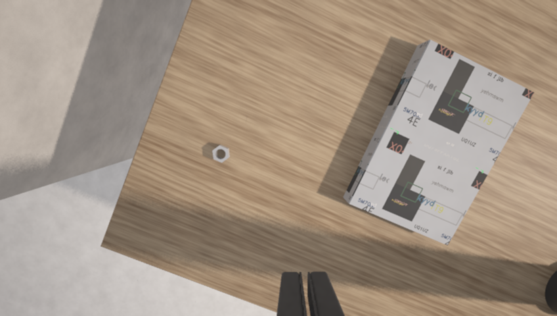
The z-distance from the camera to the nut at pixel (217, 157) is 335 mm.
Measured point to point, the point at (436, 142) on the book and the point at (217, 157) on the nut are 273 mm apart.
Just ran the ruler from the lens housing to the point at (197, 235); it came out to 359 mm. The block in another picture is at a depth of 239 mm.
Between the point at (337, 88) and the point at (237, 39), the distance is 138 mm.
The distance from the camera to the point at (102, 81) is 479 mm.
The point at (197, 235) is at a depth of 359 mm.
